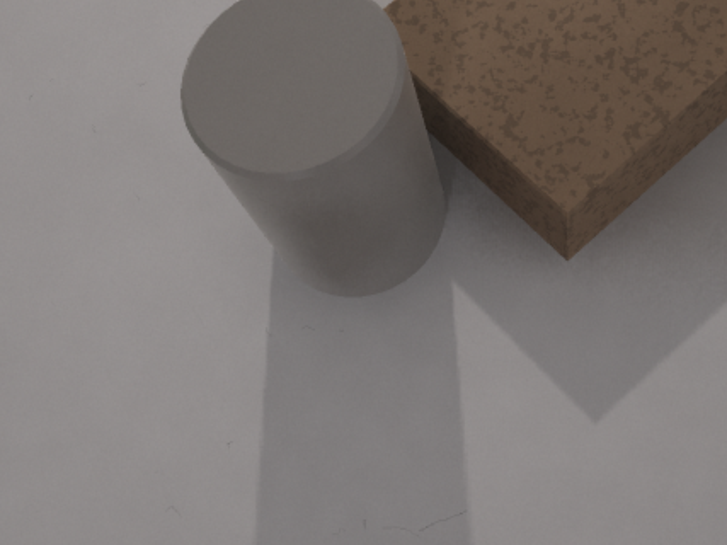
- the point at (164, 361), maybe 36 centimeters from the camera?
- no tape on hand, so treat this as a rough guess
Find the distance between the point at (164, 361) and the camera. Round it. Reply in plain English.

Along the camera's viewing axis, the point at (164, 361) is 29 centimeters out.

